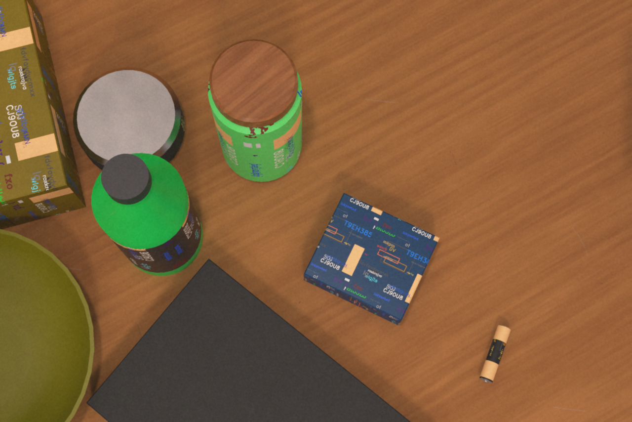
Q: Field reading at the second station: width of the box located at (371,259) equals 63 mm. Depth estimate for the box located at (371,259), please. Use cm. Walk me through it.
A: True size ≈ 6.3 cm (from the question)
Opposite edges: (322, 236), (419, 281)
Size in pixels = √((419 - 322)² + (281 - 236)²) = 107 px
Focal length ≈ 980 px
Depth = focal length · true size / size in pixels = 980 · 6.3 / 107 = 57.7 cm
